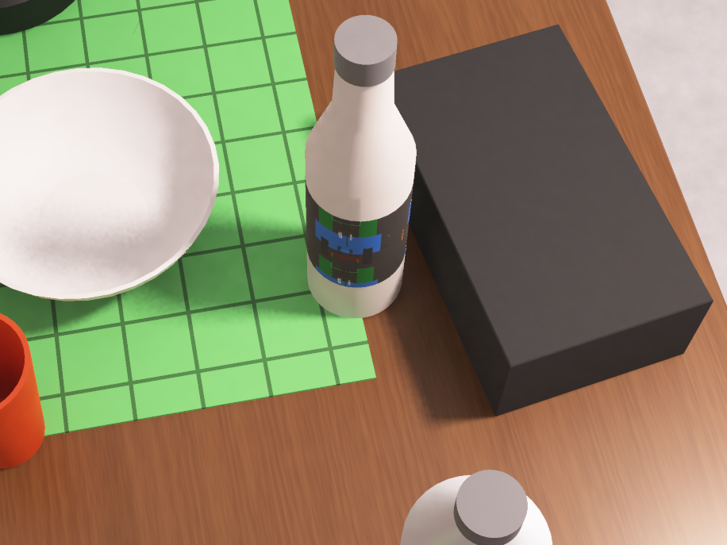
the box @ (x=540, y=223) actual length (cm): 22.3
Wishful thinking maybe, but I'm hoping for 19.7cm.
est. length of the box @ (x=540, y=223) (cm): 22.3
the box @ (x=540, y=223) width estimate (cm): 14.1
